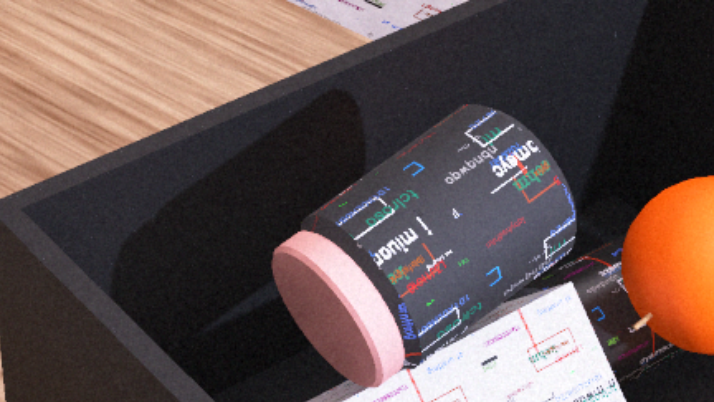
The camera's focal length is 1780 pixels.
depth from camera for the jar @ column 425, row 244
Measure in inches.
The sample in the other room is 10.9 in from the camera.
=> Approx. 28.3 in
